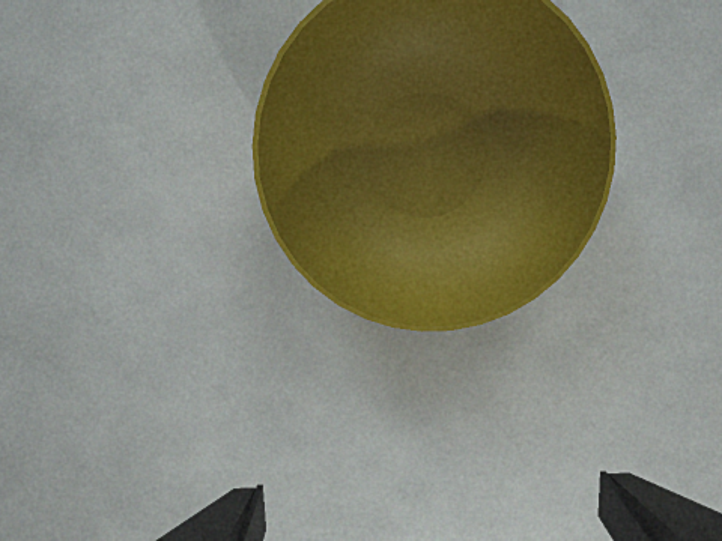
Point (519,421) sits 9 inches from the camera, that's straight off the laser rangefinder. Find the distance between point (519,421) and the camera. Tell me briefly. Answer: The range from the camera to point (519,421) is 9 inches.
